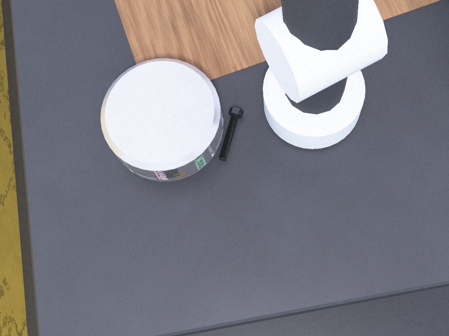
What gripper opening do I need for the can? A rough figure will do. 8 cm
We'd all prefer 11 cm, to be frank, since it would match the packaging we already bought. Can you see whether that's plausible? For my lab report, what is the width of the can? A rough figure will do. 8 cm
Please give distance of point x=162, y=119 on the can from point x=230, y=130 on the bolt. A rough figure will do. 5 cm
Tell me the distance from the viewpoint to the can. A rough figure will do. 46 cm
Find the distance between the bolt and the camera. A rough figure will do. 48 cm
